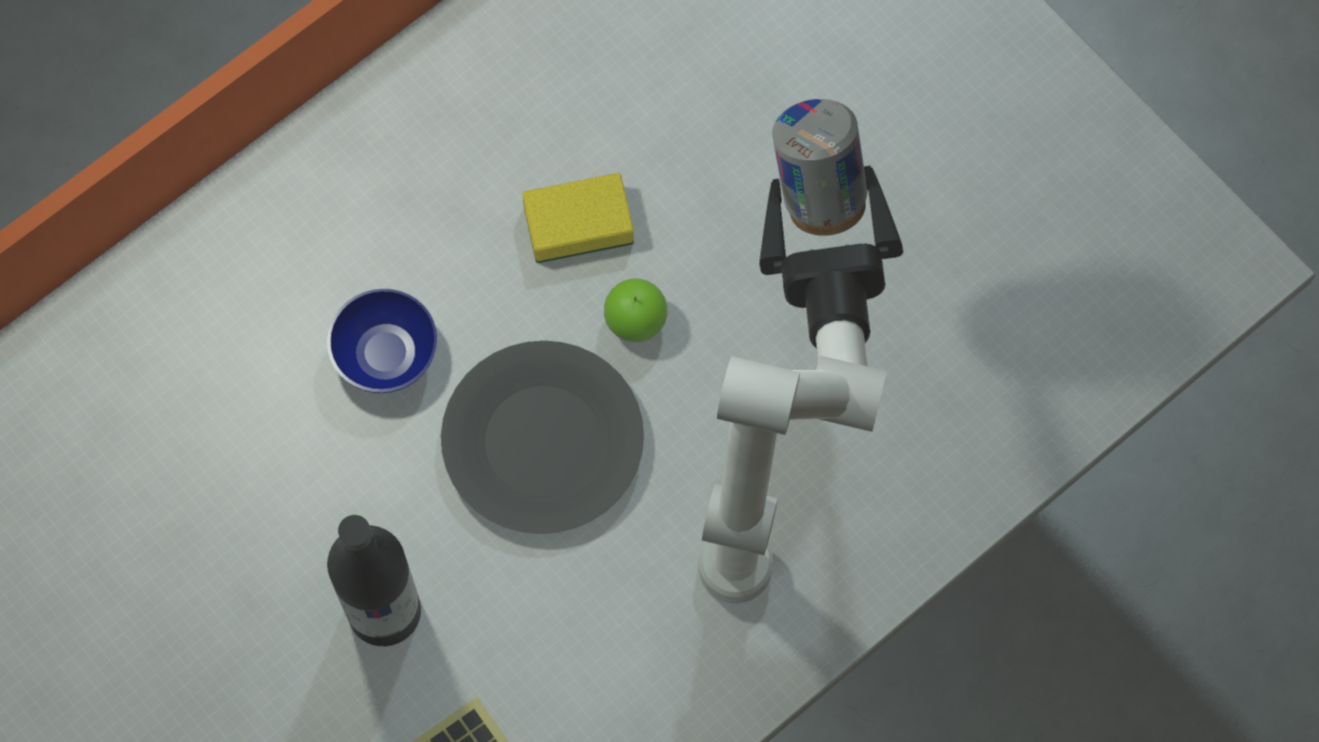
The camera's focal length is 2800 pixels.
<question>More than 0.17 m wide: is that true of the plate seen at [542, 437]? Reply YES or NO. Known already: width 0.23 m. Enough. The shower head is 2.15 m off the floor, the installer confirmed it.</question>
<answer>YES</answer>
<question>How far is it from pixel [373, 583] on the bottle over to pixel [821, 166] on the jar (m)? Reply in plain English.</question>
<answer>It comes to 0.64 m.</answer>
